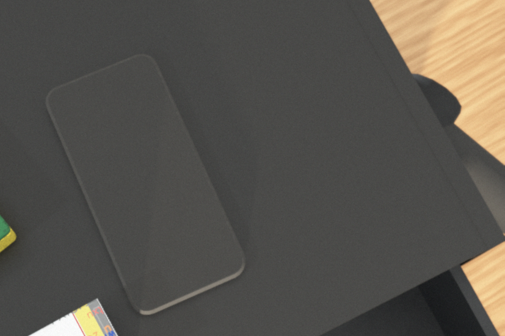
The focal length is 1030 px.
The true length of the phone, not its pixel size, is 0.16m.
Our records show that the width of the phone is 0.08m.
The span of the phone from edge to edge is 0.08m.
